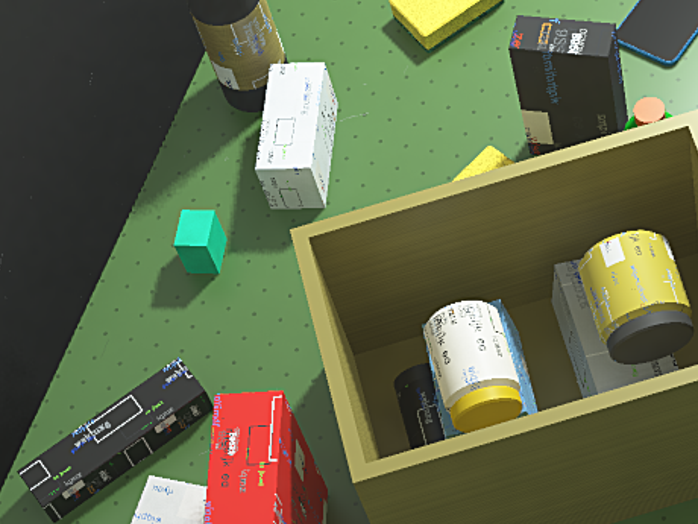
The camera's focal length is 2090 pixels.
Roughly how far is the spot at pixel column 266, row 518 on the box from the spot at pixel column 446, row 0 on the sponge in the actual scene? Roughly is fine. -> roughly 0.7 metres
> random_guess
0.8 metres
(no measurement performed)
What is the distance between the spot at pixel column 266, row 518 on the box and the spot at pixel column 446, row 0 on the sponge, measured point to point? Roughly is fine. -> 0.7 metres or so.
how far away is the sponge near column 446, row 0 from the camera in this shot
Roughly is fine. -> Close to 2.2 metres.
